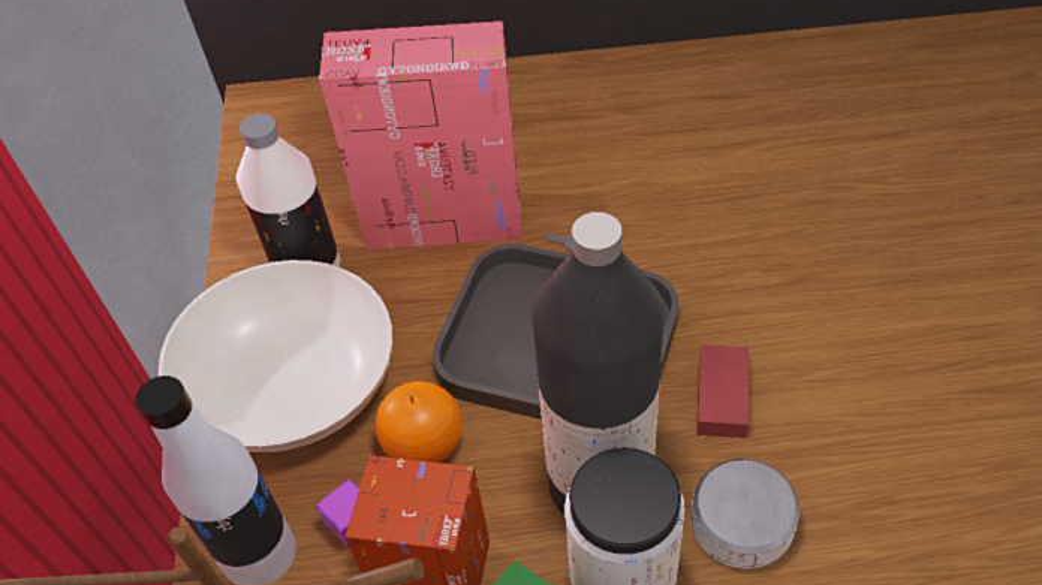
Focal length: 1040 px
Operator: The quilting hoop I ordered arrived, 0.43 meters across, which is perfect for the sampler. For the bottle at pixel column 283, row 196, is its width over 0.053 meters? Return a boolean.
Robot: true
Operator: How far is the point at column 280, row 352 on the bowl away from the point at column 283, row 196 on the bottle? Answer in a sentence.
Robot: Measured point to point, the point at column 280, row 352 on the bowl and the point at column 283, row 196 on the bottle are 0.146 meters apart.
